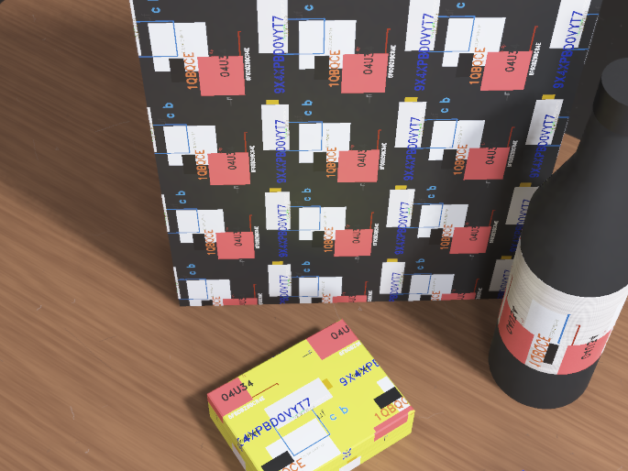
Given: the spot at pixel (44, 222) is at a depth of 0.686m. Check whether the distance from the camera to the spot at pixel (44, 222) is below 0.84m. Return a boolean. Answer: True
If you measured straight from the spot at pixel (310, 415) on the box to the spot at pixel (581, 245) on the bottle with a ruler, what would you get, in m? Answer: 0.176m
